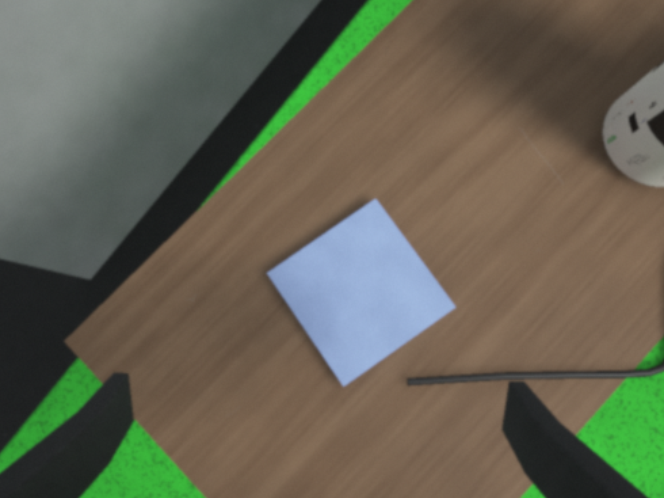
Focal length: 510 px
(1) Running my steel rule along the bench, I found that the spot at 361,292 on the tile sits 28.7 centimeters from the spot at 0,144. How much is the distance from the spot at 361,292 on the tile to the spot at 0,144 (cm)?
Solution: 28.7 centimeters
